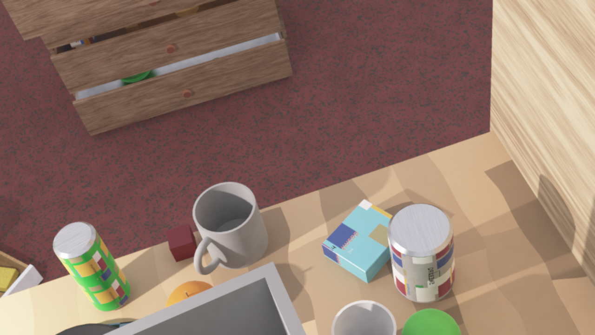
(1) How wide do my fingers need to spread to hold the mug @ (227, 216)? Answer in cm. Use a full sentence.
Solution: Edge to edge, the mug @ (227, 216) spans 8.1 cm.
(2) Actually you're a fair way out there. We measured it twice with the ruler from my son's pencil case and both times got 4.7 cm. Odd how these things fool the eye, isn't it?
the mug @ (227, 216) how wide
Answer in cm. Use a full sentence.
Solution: The span of the mug @ (227, 216) from edge to edge is 4.7 cm.
